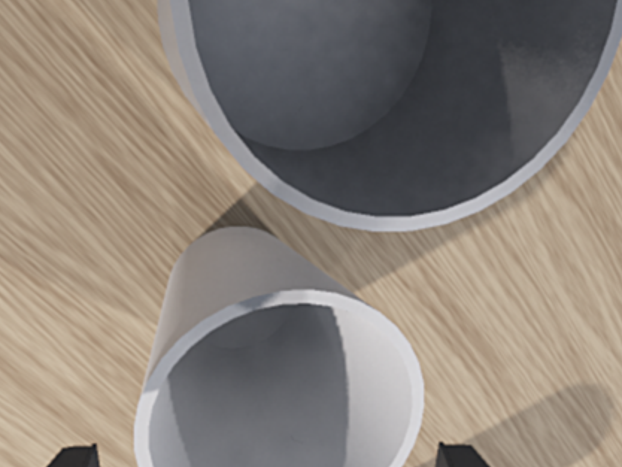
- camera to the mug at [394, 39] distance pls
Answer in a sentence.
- The mug at [394, 39] has a depth from the camera of 0.19 metres.
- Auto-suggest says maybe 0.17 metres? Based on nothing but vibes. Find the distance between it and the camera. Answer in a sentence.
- The camera sees the mug at [394, 39] at a depth of 0.19 metres.
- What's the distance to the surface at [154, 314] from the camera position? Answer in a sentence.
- The surface at [154, 314] sits 0.2 metres from the camera.
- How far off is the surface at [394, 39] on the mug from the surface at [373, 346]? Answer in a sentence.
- A straight line from the surface at [394, 39] on the mug to the surface at [373, 346] would be 0.099 metres long.
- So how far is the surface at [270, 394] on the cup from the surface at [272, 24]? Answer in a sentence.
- A string stretched from the surface at [270, 394] on the cup to the surface at [272, 24] would measure 0.115 metres.
